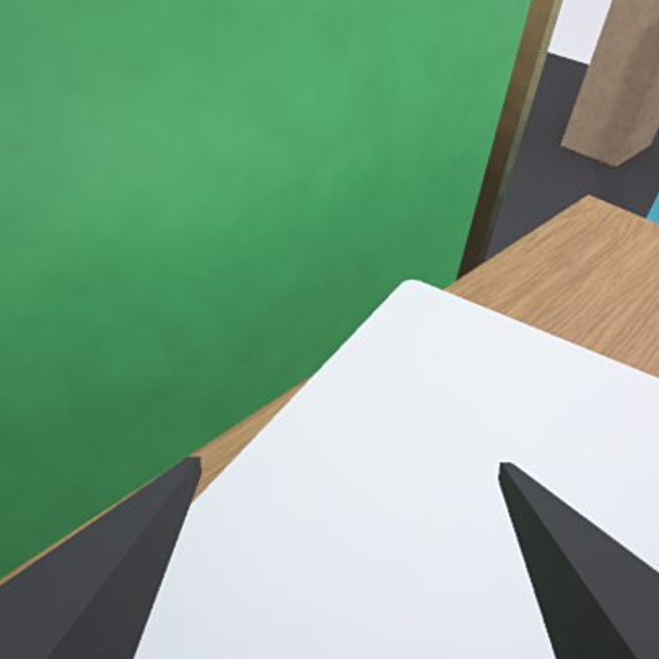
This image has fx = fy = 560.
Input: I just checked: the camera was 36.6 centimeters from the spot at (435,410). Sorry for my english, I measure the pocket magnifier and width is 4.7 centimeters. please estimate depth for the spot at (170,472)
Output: 11.1 centimeters
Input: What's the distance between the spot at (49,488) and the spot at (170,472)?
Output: 41.2 centimeters
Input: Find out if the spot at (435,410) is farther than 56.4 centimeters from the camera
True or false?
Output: false
